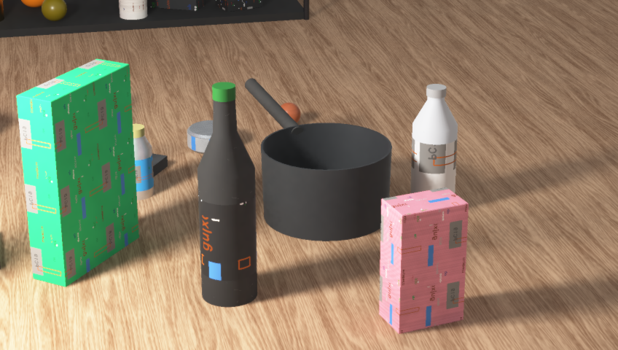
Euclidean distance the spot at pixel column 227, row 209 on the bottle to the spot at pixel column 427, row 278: 1ft.
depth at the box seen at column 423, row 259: 6ft.
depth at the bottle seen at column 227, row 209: 6ft.
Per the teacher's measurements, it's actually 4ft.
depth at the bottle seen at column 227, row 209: 4ft.
